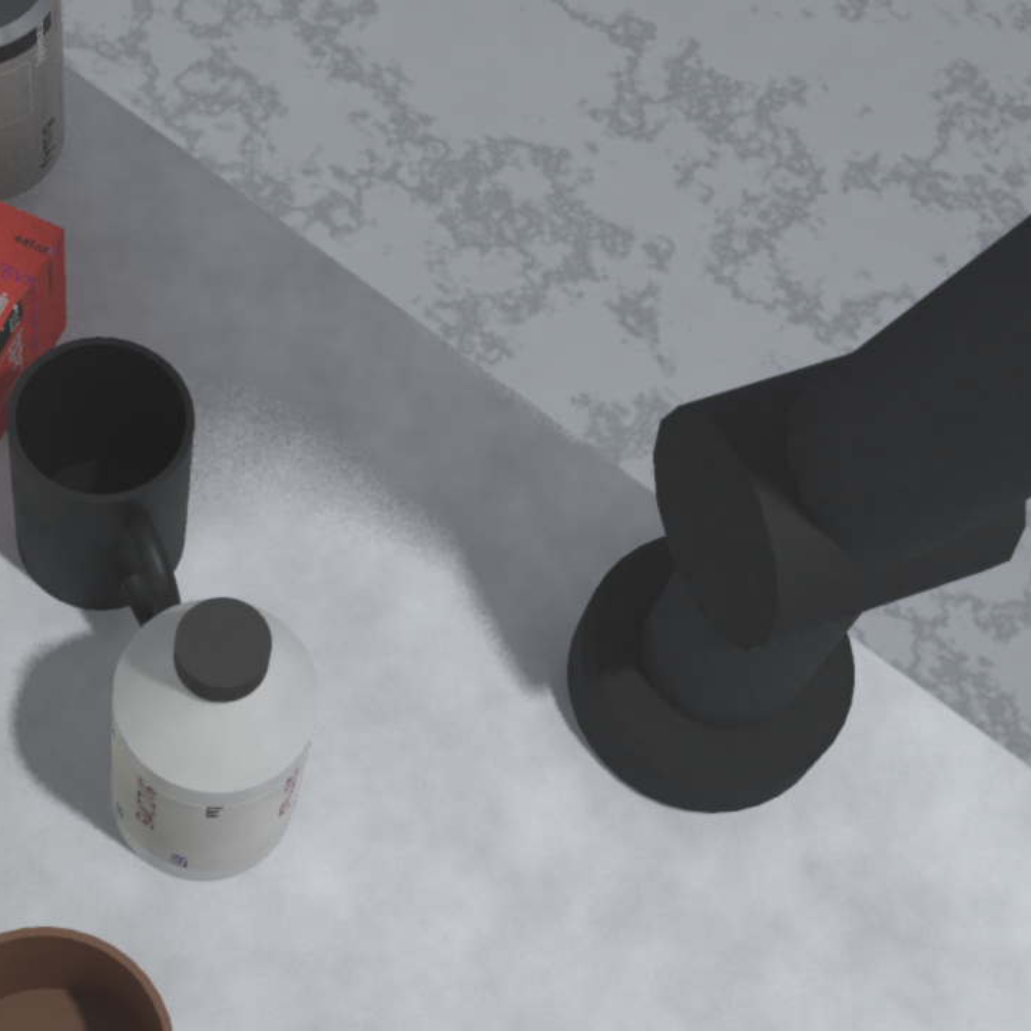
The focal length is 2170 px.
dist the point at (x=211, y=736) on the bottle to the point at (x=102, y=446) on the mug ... 19 centimetres.
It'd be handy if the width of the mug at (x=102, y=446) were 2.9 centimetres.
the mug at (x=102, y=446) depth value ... 83.7 centimetres.
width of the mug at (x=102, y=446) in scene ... 6.1 centimetres.
